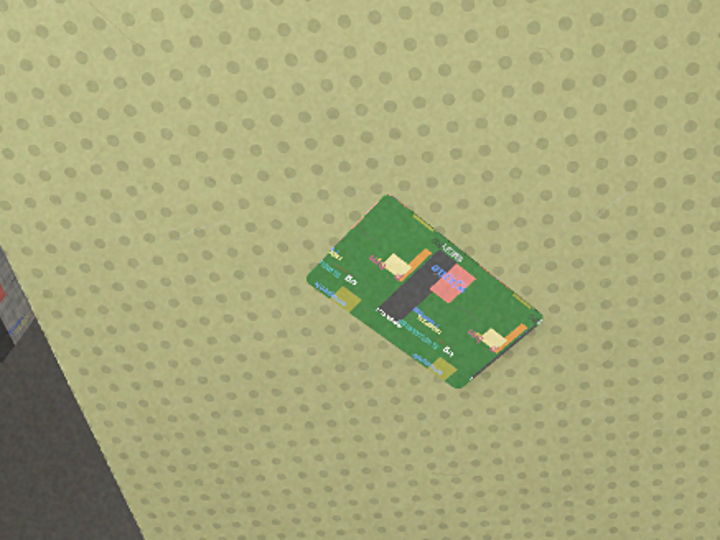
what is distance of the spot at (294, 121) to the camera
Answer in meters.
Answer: 0.32
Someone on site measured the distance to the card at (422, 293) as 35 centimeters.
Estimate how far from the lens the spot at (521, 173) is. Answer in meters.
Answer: 0.318
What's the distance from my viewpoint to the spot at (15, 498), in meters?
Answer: 1.385
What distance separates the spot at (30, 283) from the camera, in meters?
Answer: 0.37
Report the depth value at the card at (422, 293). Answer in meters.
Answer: 0.35
